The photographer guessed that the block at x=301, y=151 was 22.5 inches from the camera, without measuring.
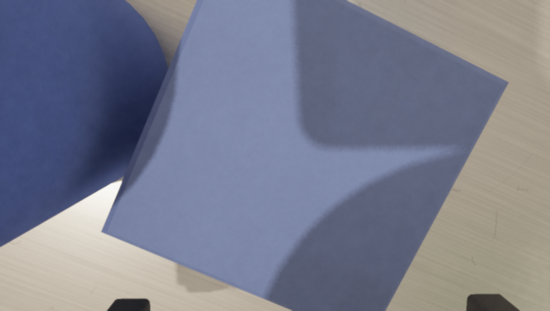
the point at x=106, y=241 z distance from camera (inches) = 4.8
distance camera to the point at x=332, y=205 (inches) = 2.6
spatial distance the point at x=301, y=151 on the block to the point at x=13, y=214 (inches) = 1.7
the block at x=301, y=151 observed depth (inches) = 2.5
